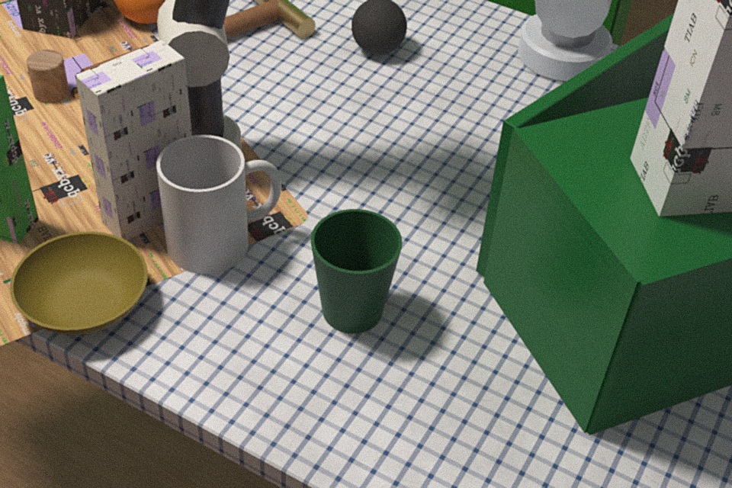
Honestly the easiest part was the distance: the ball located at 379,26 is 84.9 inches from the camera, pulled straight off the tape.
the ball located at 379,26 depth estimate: 84.9 inches
